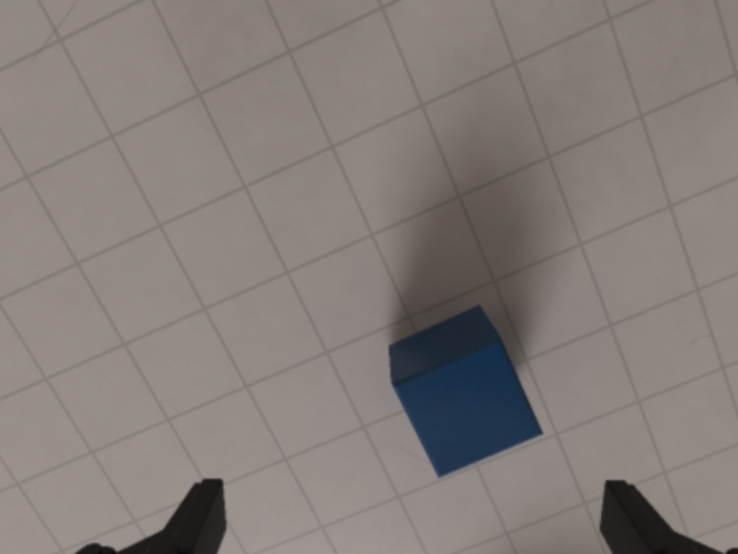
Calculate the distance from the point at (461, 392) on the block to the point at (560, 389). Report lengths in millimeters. My estimate is 56 mm.
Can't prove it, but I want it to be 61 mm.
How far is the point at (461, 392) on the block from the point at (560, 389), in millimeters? Straight line: 56 mm.
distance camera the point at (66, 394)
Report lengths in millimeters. 206 mm.
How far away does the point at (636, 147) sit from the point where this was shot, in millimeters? I'd estimate 184 mm.
